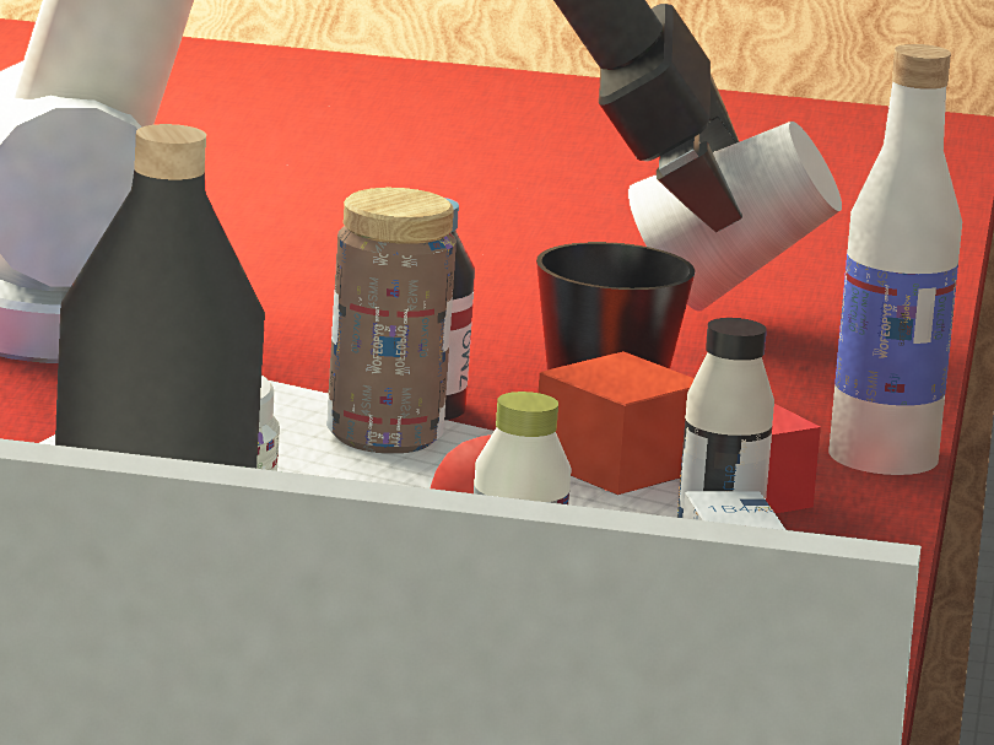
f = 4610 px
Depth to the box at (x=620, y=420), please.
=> 2.45 meters
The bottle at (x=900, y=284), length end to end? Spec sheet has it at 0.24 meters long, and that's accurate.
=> 0.24 meters
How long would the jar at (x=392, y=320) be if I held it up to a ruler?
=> 0.15 meters
